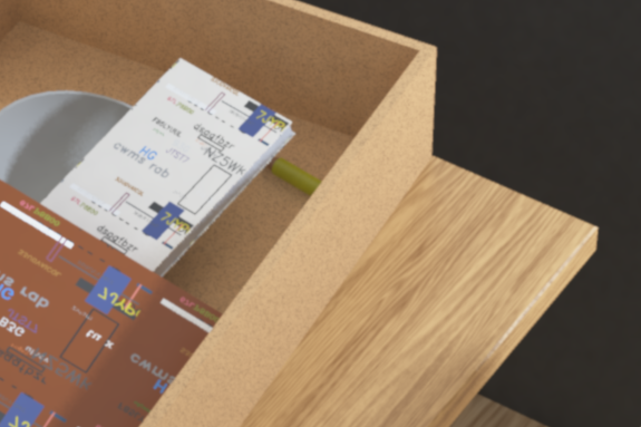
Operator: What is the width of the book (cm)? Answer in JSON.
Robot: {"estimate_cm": 17}
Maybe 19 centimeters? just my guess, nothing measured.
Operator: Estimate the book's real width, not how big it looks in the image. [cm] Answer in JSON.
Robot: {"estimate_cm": 17}
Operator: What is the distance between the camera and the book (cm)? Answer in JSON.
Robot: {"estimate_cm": 234}
